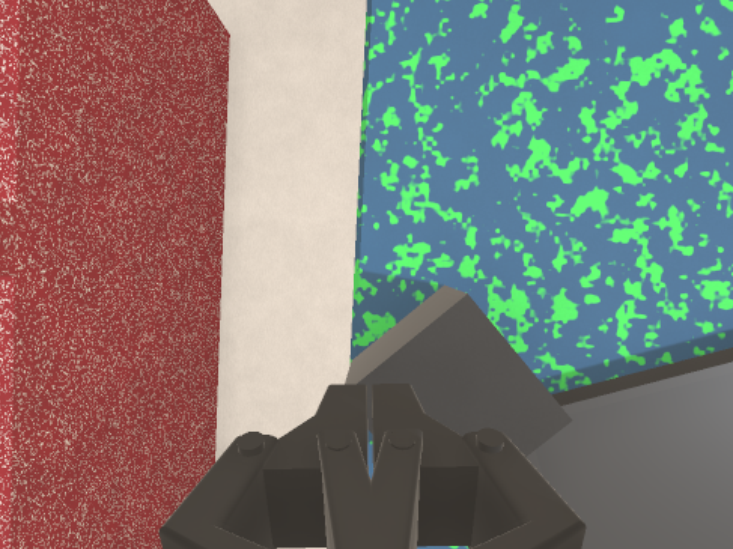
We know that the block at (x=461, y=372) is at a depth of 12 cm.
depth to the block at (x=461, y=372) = 12 cm
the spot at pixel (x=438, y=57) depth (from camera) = 16.1 cm
